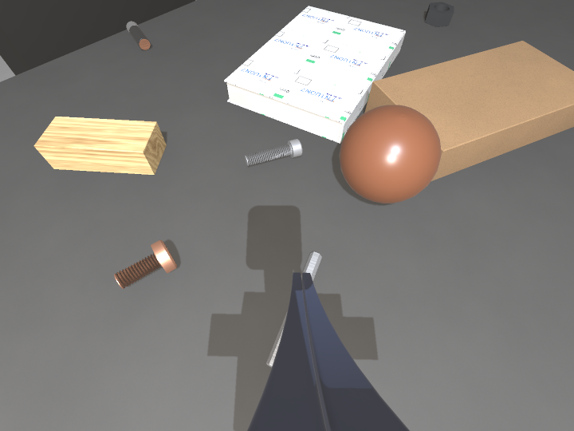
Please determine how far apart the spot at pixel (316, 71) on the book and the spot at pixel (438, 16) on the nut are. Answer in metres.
0.228 metres

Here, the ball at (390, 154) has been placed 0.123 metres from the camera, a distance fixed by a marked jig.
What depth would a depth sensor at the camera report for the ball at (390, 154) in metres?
0.123 metres

